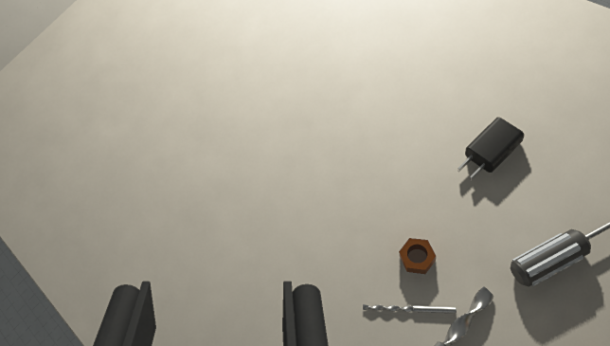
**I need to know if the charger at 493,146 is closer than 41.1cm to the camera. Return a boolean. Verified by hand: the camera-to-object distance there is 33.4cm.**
True

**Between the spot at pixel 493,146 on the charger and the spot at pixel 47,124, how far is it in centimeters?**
36.8

